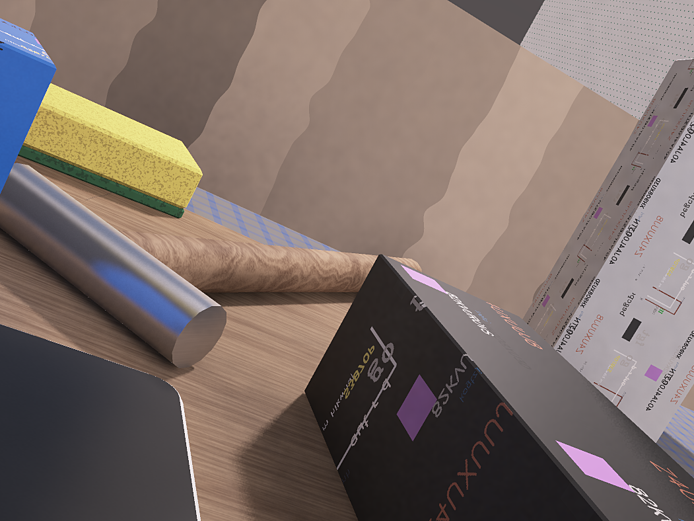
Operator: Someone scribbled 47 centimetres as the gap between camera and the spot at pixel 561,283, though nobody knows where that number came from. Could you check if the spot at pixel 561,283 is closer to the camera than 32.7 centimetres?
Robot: no
